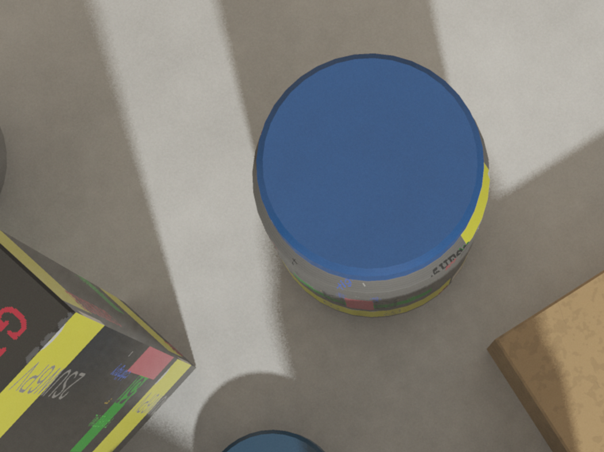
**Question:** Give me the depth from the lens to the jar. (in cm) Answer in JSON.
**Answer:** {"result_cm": 42.2}

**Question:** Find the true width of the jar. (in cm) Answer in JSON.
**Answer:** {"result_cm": 7}

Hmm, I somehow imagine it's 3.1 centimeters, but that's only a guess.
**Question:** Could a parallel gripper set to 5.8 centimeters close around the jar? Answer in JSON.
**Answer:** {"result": false}

